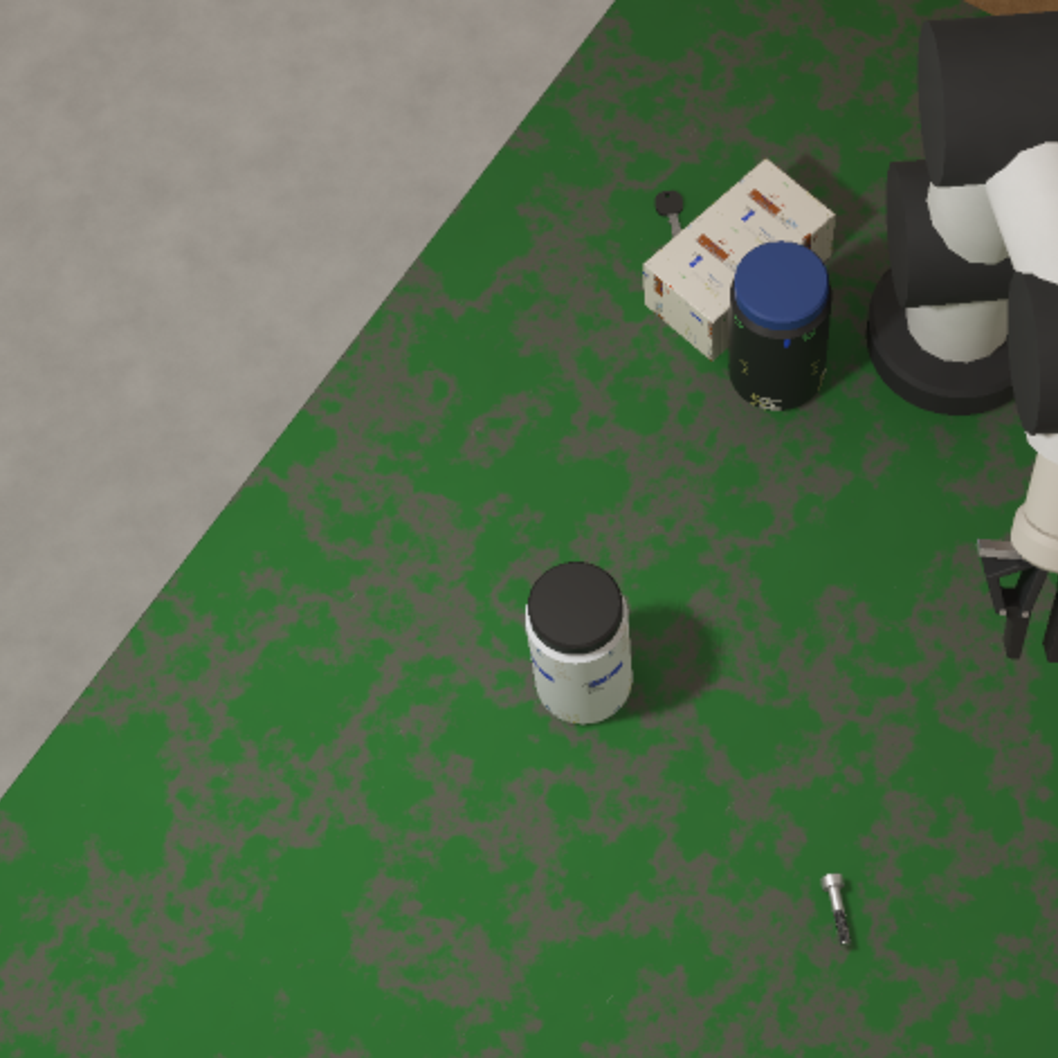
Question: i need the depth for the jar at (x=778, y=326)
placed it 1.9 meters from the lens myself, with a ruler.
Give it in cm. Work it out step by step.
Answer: Depth ≈ 190.0 cm (as stated)
So the depth is 190.0 cm.
